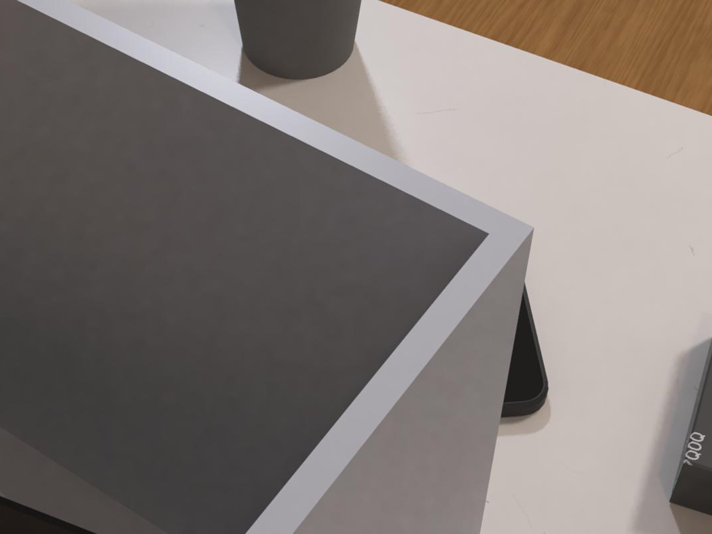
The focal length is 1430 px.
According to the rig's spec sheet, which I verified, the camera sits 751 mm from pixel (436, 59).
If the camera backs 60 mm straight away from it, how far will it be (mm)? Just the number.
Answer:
811
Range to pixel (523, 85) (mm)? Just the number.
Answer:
739
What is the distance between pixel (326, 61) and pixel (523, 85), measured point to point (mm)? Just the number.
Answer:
102
